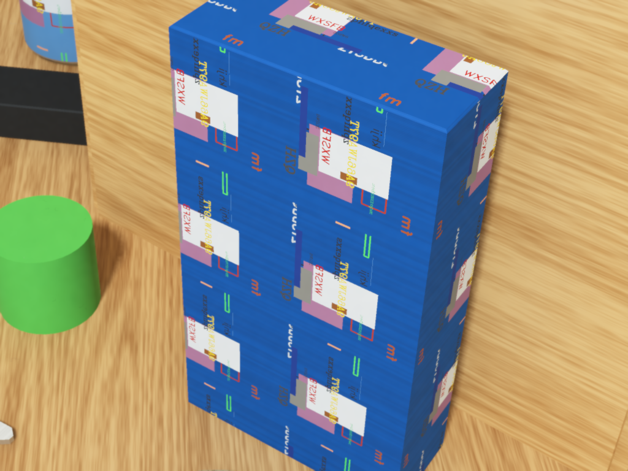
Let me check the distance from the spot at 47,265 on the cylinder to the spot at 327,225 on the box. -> Roughly 6 inches.
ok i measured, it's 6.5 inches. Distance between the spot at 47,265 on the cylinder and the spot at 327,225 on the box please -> 6.5 inches.
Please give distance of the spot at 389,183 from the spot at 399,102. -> Roughly 1.1 inches.
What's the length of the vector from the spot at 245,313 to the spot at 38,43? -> Roughly 12.7 inches.
